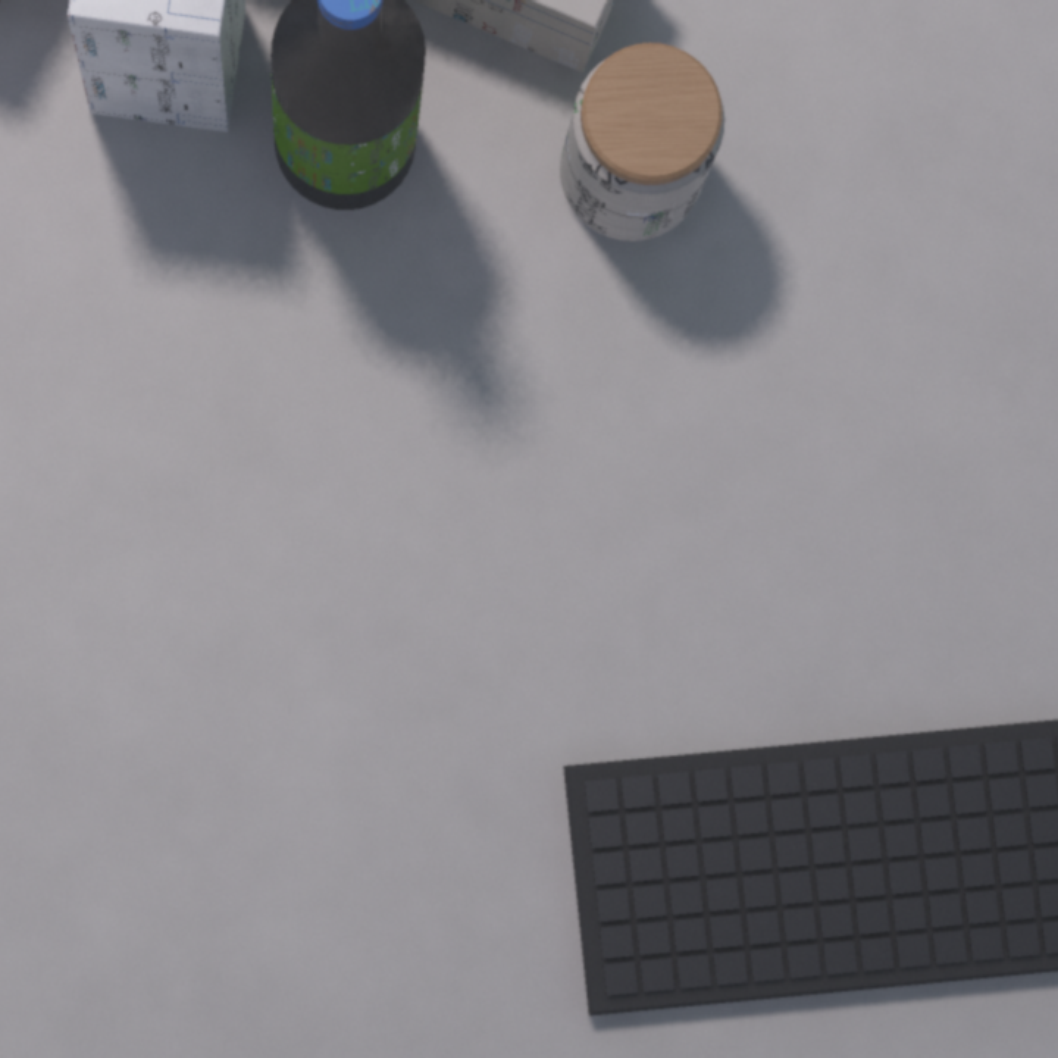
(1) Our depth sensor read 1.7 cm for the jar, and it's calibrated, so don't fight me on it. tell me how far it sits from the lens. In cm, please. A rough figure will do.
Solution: That 1.7 cm doesn't fit this picture. I'd estimate 199 cm.
